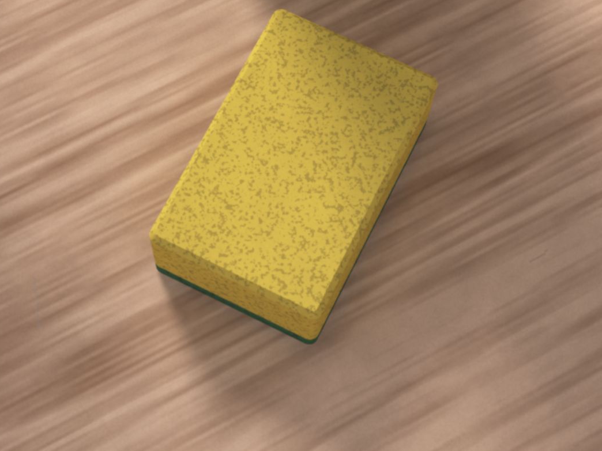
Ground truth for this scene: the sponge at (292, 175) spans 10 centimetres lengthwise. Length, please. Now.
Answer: 10 centimetres end to end.
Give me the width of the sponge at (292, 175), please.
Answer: 6.4 centimetres wide.
